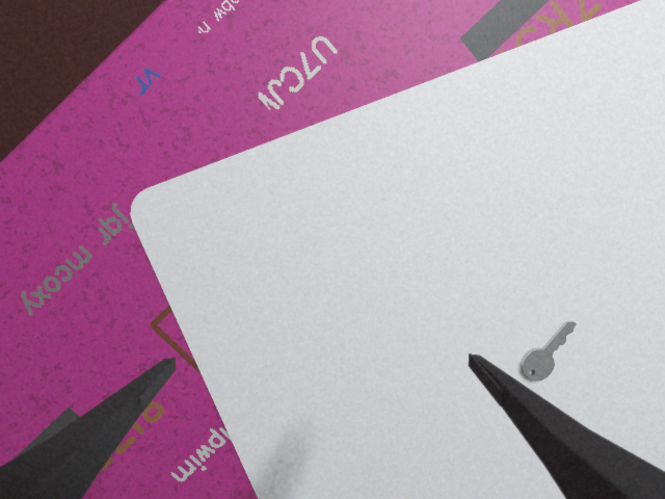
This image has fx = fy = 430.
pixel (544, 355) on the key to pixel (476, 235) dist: 9.1 cm
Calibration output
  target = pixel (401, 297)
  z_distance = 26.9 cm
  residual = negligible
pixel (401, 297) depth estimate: 26.9 cm
